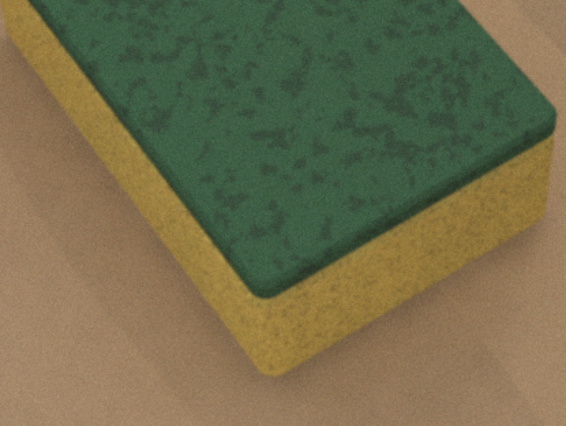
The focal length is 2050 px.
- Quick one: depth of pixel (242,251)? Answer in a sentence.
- The distance between the lens and pixel (242,251) is 391 millimeters.
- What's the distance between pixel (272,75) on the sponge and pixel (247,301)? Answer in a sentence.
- The distance from pixel (272,75) on the sponge to pixel (247,301) is 48 millimeters.
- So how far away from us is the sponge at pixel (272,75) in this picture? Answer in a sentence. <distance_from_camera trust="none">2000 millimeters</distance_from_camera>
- The depth of the sponge at pixel (272,75) is 414 millimeters.
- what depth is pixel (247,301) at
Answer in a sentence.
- In camera coordinates, pixel (247,301) has a depth of 397 millimeters.
